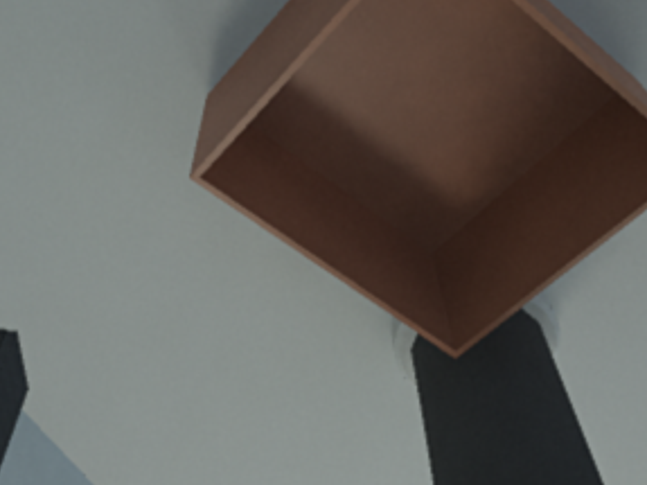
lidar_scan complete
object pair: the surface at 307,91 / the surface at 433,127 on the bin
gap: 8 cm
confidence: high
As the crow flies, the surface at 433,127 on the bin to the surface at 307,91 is 8 cm.
